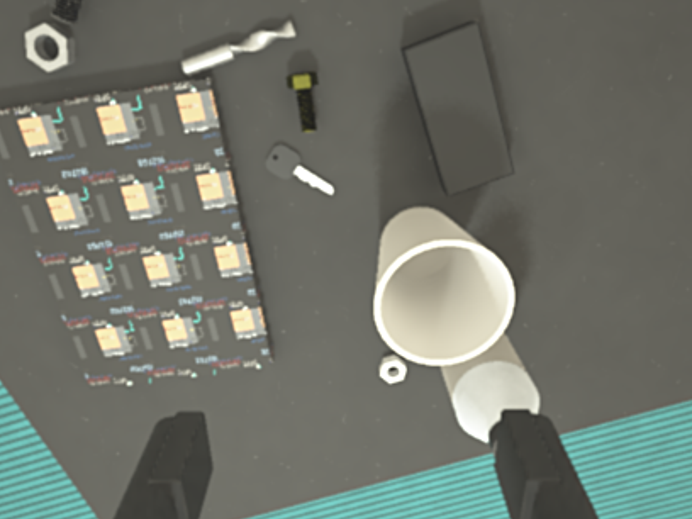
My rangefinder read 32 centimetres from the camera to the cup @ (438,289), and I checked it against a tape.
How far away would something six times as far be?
192 centimetres
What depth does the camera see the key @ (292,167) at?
30.8 centimetres
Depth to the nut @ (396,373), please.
35.9 centimetres
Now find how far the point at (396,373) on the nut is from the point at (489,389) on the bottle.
9.1 centimetres
